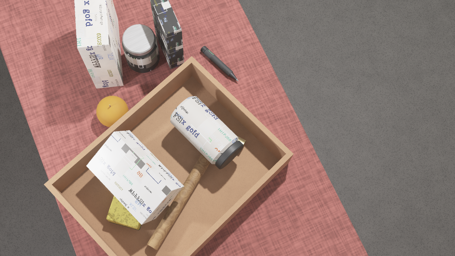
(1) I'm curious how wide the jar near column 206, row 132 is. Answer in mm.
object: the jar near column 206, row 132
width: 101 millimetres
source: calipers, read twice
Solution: 101 millimetres
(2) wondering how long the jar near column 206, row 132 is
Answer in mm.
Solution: 212 millimetres
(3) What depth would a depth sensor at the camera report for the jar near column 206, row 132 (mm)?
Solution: 1590 millimetres
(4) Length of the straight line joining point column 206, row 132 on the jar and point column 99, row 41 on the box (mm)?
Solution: 368 millimetres
